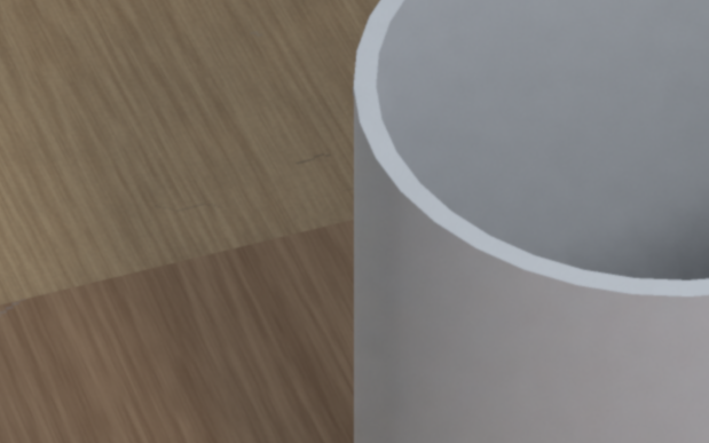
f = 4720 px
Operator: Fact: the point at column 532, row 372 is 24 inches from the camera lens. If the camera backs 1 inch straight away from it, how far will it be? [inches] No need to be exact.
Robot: 25
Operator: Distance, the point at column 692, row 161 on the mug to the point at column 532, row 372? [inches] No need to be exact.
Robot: 3
